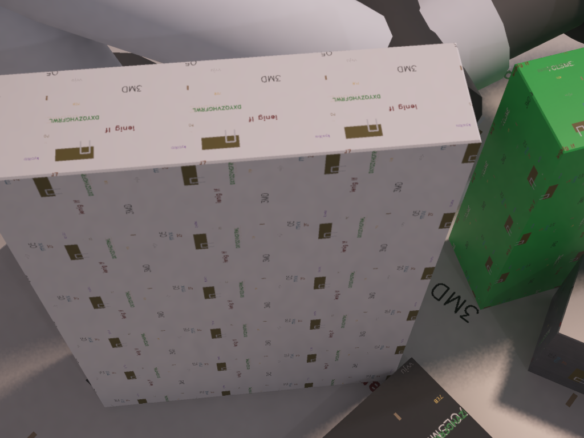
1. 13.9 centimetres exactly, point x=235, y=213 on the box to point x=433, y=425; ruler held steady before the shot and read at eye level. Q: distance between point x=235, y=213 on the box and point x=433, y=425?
13.9 centimetres
